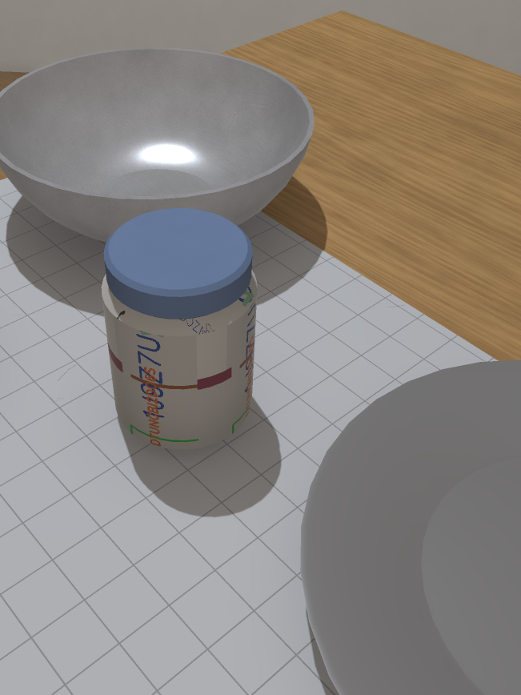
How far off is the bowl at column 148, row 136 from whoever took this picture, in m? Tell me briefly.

I'd say 0.549 m.

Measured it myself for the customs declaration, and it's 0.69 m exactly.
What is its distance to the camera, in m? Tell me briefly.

Using the given value, 0.69 m.

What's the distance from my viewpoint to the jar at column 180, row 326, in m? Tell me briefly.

It's 0.387 m away.

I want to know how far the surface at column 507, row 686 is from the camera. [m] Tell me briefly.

The depth is 0.356 m.

